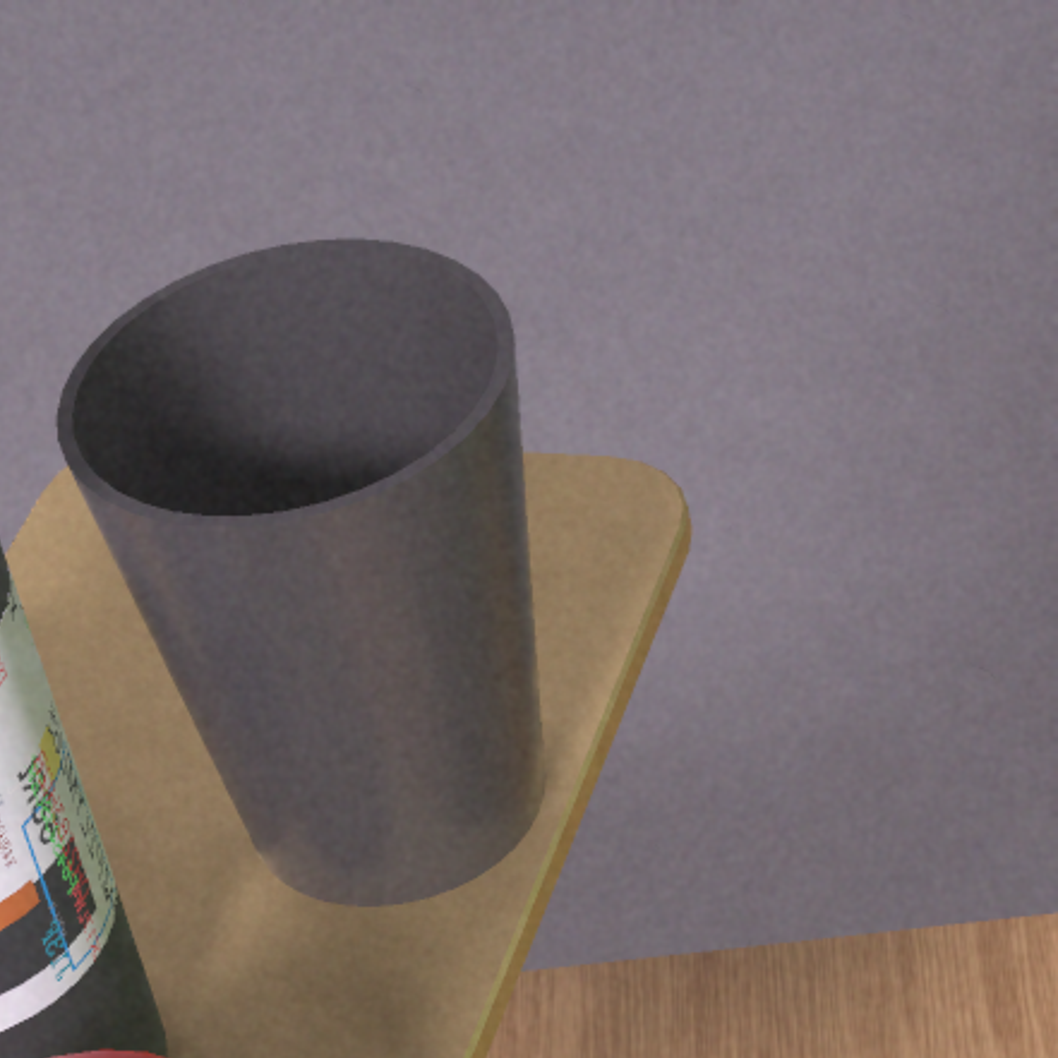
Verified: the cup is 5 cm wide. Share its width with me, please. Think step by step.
True size ≈ 5.0 cm, as given
Answer: 5.0 cm
